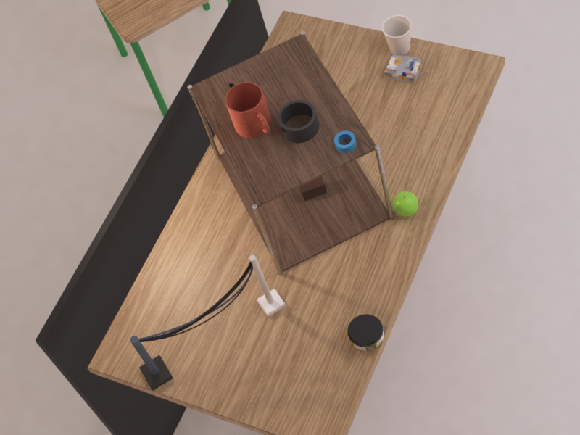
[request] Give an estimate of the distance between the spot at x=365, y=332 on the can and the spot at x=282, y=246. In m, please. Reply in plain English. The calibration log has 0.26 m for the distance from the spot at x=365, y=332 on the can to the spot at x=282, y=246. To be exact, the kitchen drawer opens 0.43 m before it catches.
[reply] In the real scene, the spot at x=365, y=332 on the can and the spot at x=282, y=246 are separated by 0.26 m, point to point.
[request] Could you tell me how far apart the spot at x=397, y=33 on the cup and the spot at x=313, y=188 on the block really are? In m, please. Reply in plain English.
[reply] Between the spot at x=397, y=33 on the cup and the spot at x=313, y=188 on the block, the distance is 0.42 m.
